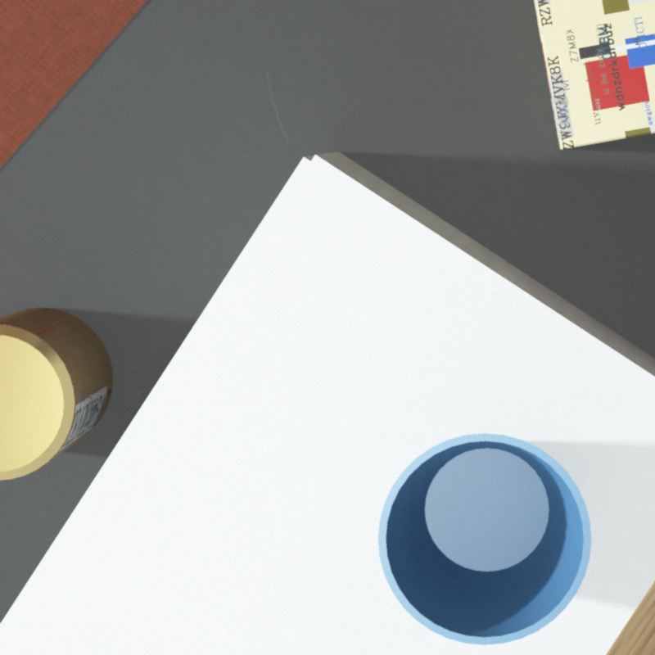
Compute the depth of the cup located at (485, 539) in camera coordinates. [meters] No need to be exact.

about 1.16 m

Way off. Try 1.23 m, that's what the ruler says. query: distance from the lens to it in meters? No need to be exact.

1.23 m

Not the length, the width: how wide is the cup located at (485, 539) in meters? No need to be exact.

about 0.09 m

